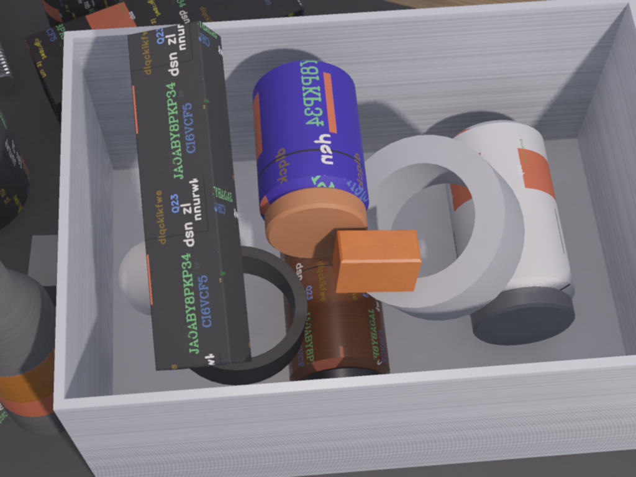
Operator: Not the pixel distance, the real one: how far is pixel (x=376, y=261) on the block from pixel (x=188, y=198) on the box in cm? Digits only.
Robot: 11.8
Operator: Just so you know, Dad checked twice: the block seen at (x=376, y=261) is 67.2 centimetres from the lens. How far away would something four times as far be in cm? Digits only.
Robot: 268.8
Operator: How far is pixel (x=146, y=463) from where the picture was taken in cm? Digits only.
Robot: 71.4
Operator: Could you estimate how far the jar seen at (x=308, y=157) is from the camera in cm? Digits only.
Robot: 68.1
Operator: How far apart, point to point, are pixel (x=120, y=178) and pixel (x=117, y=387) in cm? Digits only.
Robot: 17.3
